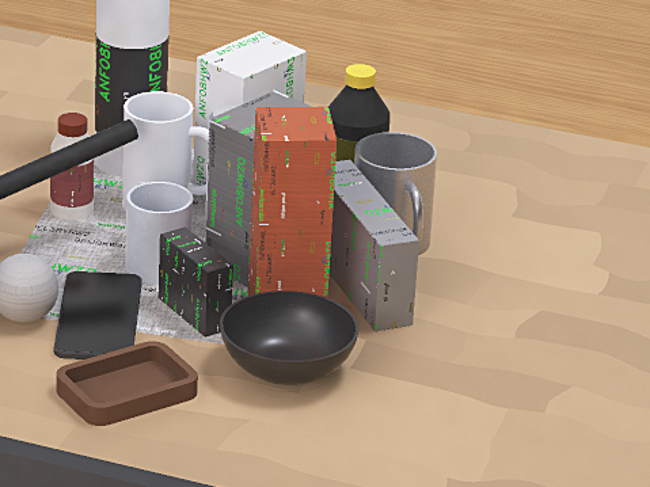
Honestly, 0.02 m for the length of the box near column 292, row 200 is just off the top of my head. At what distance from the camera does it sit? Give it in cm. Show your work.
Real span ~ 17.5 cm
Edge pixels: (289, 289), (296, 108)
Span in pixels = sqrt((296 - 289)**2 + (289 - 108)**2) = 181 px
Focal length ~ 2960 px
Depth = focal length * real span / span in pixels = 2960 * 17.5 / 181 = 286.2 cm
